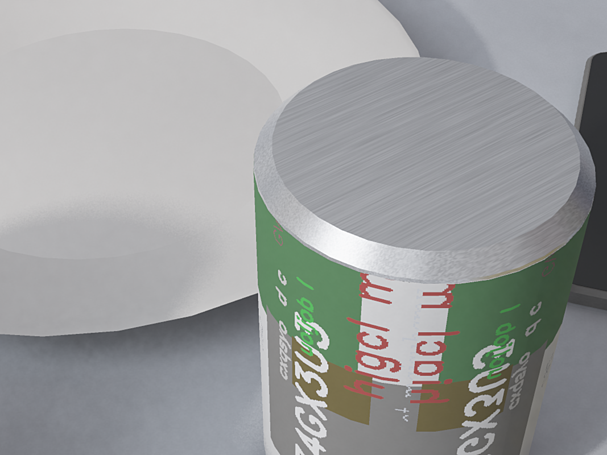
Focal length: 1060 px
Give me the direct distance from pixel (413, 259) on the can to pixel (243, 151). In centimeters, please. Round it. 20 cm
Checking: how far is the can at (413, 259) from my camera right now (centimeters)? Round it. 20 cm
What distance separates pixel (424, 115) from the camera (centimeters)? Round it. 24 cm
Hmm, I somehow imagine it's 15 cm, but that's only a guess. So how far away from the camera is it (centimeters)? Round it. 24 cm
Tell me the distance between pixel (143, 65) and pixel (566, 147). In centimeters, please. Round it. 25 cm
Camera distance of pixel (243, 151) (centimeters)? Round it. 39 cm
